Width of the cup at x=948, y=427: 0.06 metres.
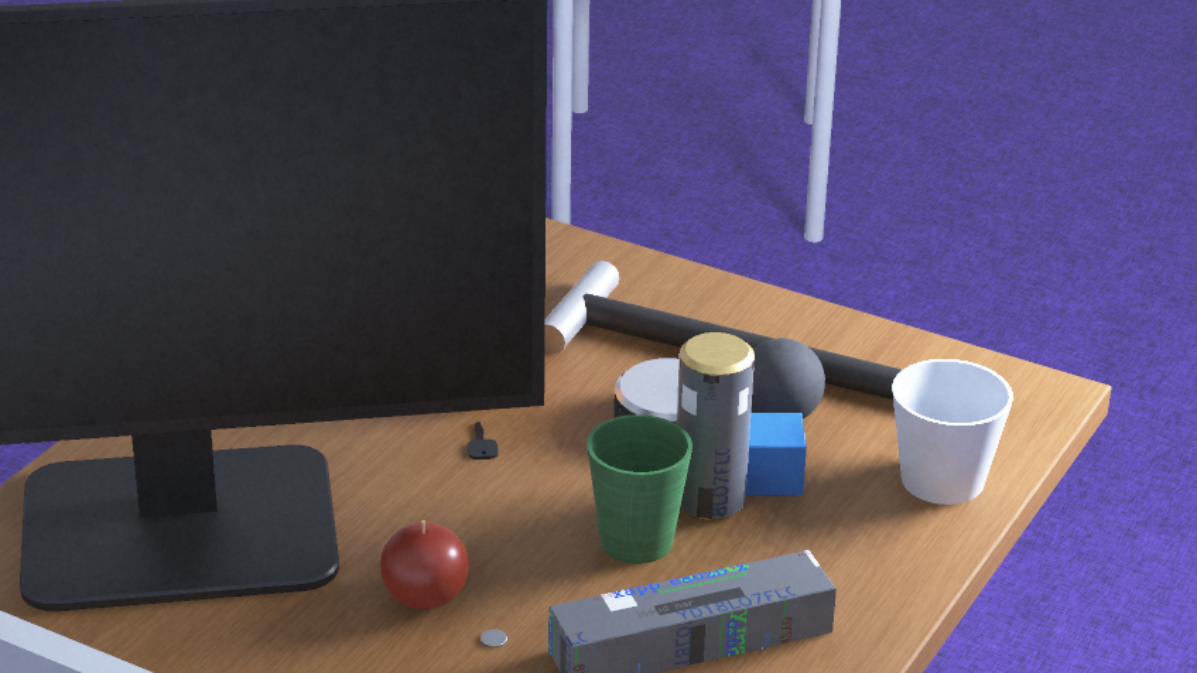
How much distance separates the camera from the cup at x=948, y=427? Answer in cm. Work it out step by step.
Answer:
Physical span: about 6.0 cm (your figure)
Endpoints: (896, 431), (1001, 431)
Span in pixels = 1001 - 896 = 105 px
Focal length: about 2540 px
Distance = focal length * physical span / span in pixels = 2540 * 6.0 / 105 = 145.1 cm
